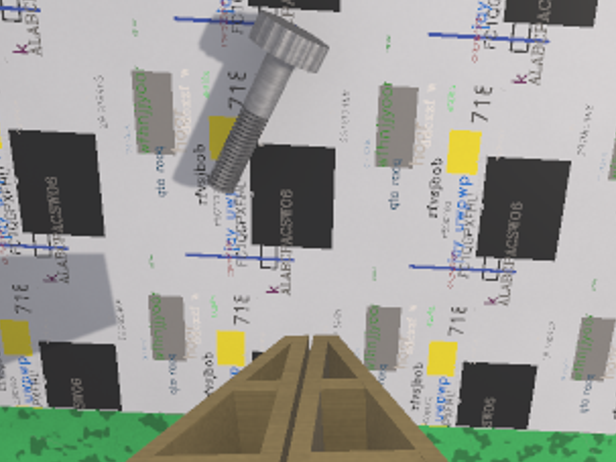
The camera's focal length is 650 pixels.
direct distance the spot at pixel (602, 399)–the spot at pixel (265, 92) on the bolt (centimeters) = 10.8
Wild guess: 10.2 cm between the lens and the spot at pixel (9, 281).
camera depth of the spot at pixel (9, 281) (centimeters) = 15.7
